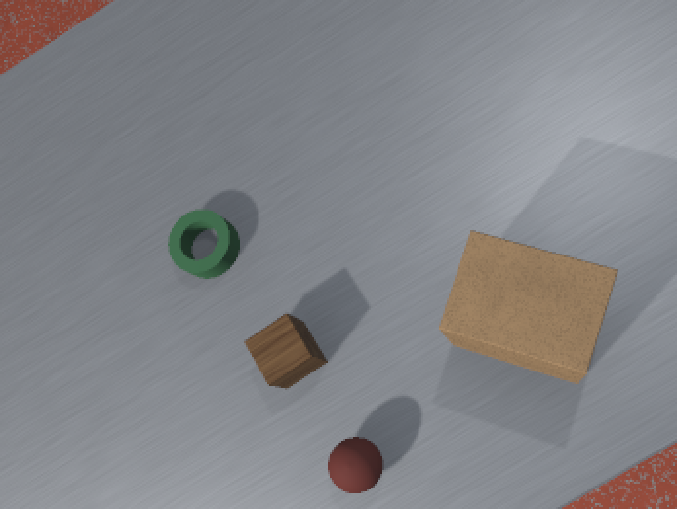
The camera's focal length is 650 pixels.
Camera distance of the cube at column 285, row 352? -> ~471 mm.
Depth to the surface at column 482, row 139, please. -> ~514 mm.
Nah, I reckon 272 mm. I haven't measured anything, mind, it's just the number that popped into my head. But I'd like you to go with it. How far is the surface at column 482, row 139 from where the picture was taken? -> ~514 mm.
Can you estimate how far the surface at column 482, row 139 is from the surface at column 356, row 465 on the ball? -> ~269 mm.
